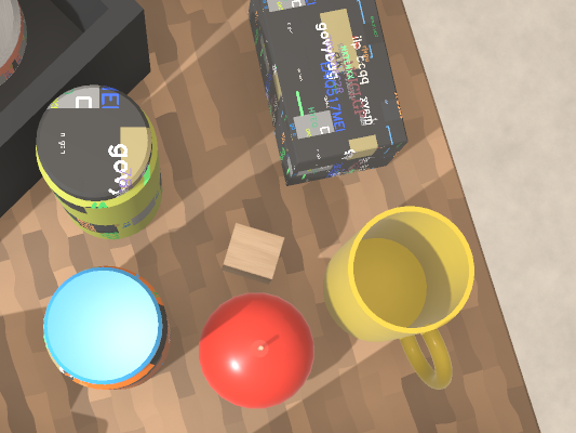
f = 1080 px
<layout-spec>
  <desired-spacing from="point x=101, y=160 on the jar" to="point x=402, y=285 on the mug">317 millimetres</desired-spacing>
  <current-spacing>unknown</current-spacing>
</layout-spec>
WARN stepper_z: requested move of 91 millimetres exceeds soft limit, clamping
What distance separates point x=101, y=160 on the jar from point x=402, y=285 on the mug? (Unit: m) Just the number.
0.242
